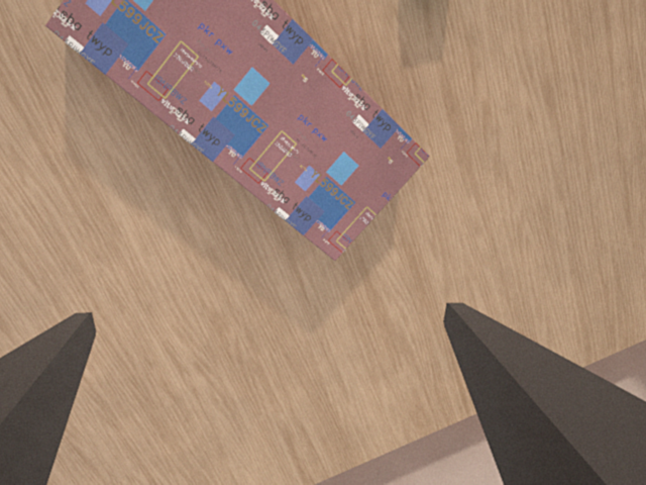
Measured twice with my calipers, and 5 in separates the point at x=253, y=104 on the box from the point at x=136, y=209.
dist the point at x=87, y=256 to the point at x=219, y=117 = 6 in
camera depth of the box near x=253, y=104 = 12 in
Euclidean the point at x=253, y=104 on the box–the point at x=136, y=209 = 5 in
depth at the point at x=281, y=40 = 12 in
